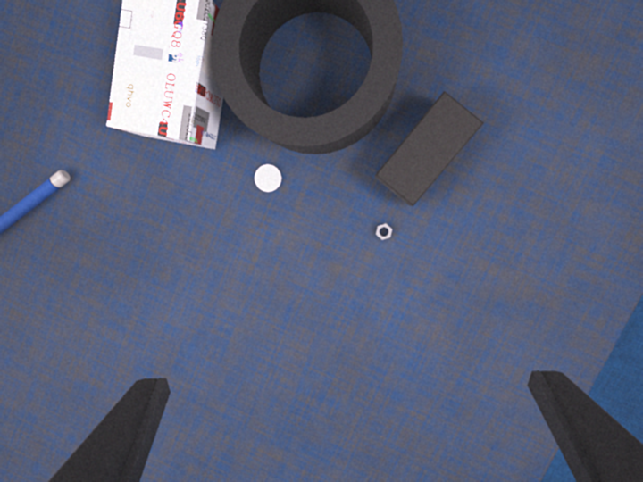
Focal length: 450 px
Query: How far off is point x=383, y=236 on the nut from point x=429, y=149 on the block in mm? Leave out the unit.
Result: 65
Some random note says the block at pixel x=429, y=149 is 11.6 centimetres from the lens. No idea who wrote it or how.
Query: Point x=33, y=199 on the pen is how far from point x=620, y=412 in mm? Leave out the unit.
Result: 1093
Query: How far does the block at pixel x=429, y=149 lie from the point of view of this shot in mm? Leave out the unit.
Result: 266
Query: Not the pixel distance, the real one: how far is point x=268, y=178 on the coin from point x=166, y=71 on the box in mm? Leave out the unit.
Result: 90
